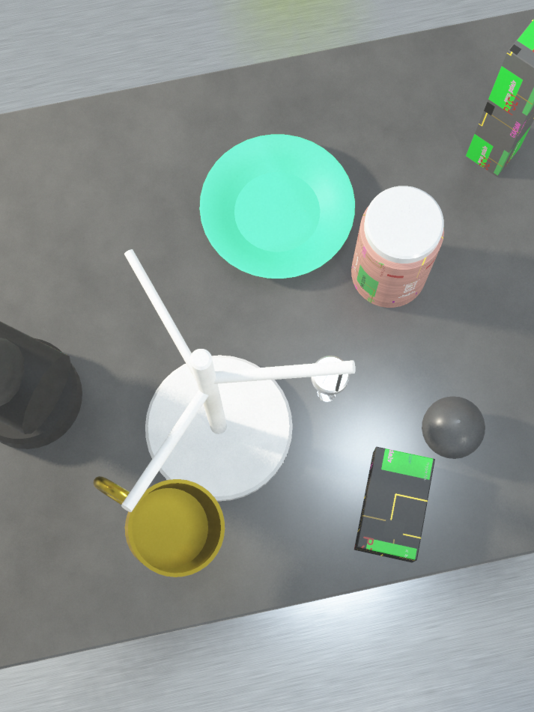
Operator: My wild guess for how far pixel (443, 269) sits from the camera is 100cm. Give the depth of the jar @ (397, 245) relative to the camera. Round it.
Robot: 89cm
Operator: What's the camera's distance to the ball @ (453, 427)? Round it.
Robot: 93cm
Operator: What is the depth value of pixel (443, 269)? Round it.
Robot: 103cm
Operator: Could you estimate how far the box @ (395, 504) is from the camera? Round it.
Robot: 93cm
